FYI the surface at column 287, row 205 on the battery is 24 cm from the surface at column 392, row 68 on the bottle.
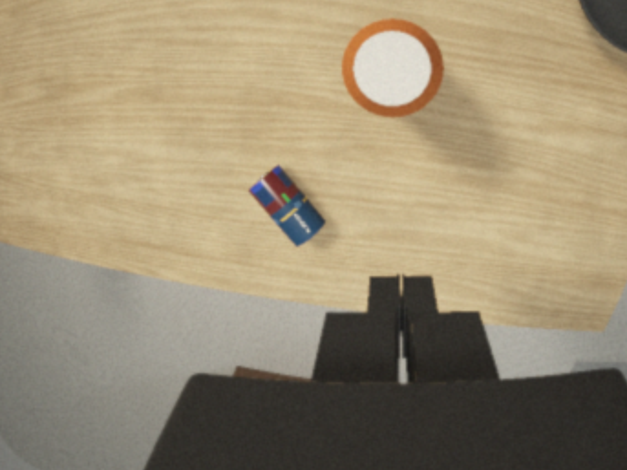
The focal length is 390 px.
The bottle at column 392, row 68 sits 19.4 cm from the camera.
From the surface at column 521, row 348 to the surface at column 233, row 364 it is 185.6 cm.
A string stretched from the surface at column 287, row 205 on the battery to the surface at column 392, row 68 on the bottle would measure 24 cm.
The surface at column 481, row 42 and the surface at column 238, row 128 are 28.6 cm apart.
